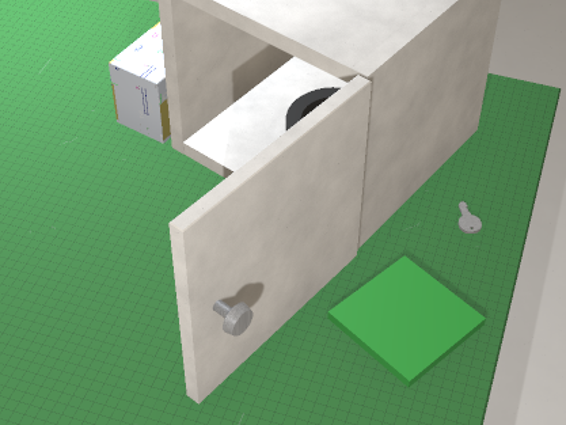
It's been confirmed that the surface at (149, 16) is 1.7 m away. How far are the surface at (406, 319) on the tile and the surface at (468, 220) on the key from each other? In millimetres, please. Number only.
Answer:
198
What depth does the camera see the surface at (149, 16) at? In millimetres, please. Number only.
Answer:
1700
